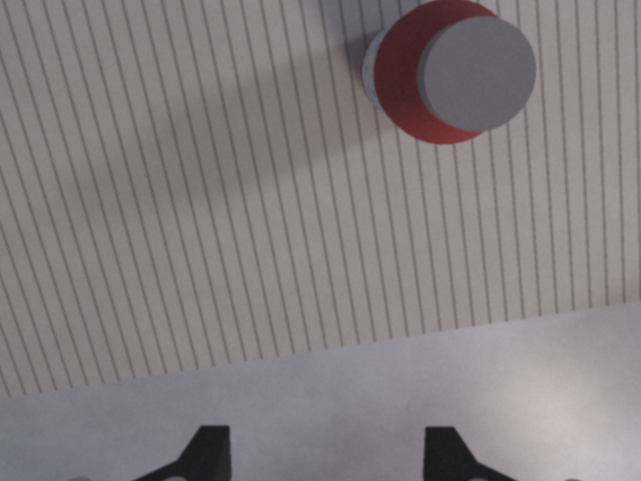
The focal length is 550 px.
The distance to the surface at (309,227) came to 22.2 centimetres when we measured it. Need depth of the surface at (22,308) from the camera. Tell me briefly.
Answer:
23.4 centimetres from the camera.
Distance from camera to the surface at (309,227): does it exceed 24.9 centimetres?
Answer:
No
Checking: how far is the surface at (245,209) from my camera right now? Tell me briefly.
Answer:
That's 22 centimetres.
